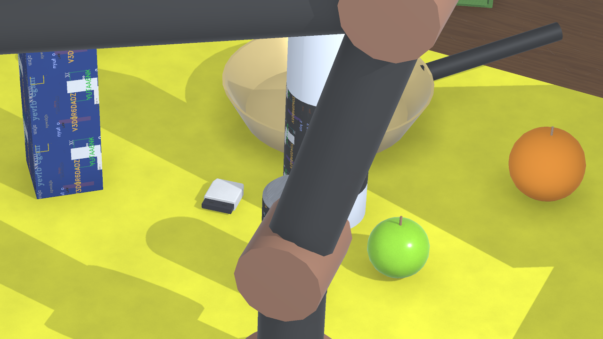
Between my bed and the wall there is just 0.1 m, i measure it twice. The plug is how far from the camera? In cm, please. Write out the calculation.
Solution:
Real size ≈ 3.7 cm
Endpoints: (206, 192), (240, 199)
Size in the image = √((240 − 206)² + (199 − 192)²) = 35 px
Focal length ≈ 1590 px
Depth = focal length × real size ÷ size in the image = 1590 × 3.7 ÷ 35 = 168.1 cm
